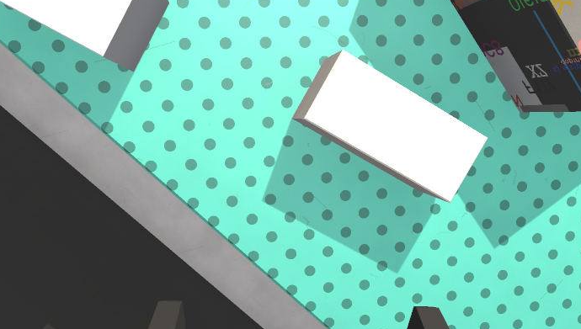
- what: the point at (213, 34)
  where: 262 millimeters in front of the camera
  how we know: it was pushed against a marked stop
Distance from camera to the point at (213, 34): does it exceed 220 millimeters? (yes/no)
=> yes
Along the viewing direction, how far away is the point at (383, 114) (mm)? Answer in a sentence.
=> The depth is 240 millimeters.
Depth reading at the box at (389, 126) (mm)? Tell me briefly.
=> 241 millimeters from the camera.
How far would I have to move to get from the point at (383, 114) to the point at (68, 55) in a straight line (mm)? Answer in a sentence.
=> It comes to 181 millimeters.
